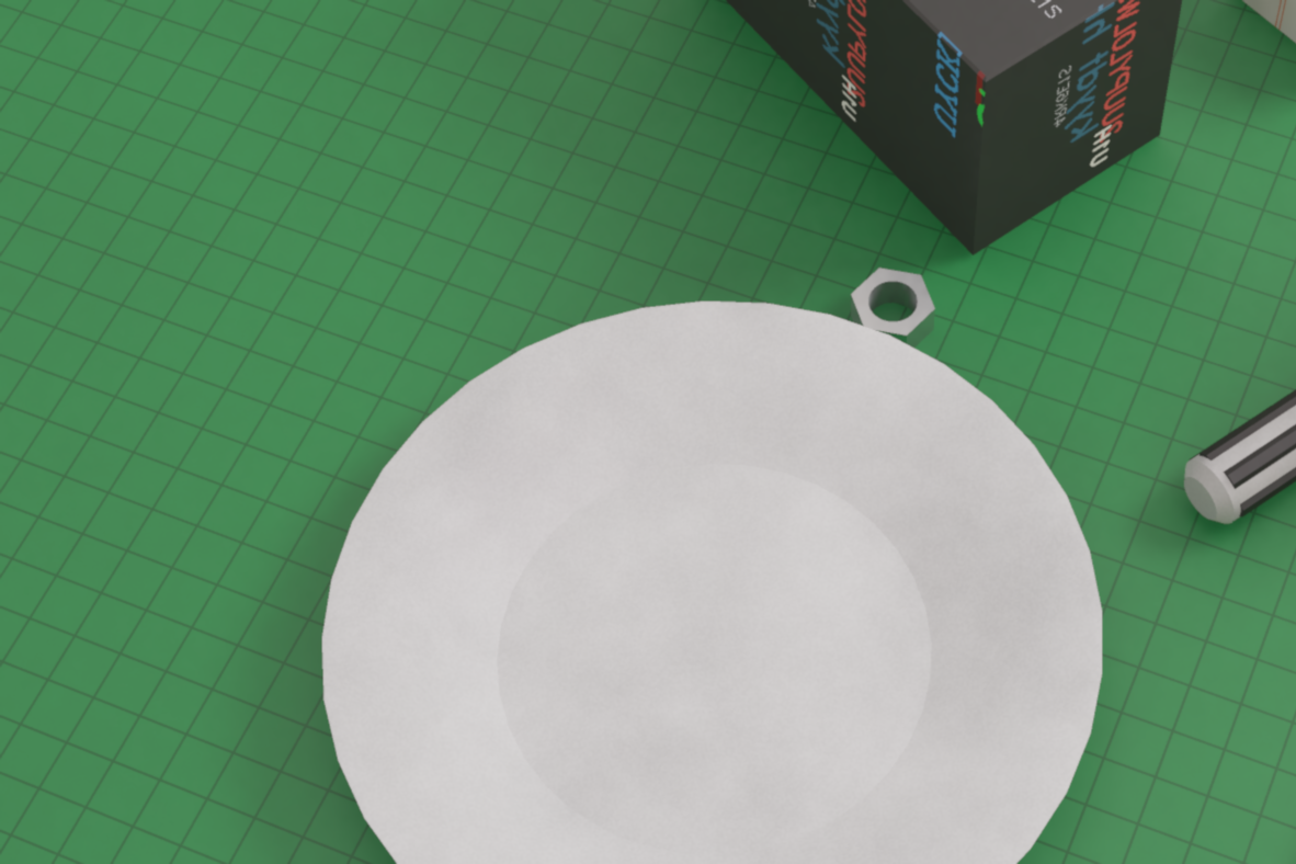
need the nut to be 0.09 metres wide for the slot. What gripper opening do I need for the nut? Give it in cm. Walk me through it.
Depth ≈ 69.5 cm
Edges: (859, 287), (933, 318)
Apparent span = √((933 − 859)² + (318 − 287)²) = 80 px
Focal length ≈ 2680 px
Actual span = depth × apparent span ÷ focal length = 69.5 × 80 ÷ 2680 = 2.1 cm
